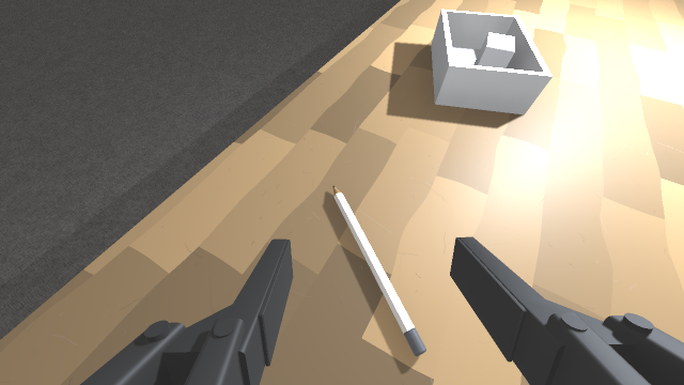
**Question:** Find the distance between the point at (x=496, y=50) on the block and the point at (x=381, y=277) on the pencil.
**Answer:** The 3D distance between the point at (x=496, y=50) on the block and the point at (x=381, y=277) on the pencil comes to 0.321m.

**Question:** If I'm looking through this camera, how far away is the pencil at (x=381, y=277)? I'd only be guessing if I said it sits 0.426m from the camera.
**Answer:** Seen from the camera, the pencil at (x=381, y=277) lies at a depth of 0.187m.

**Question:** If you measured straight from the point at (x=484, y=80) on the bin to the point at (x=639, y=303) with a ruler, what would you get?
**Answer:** As the crow flies, the point at (x=484, y=80) on the bin to the point at (x=639, y=303) is 0.242m.

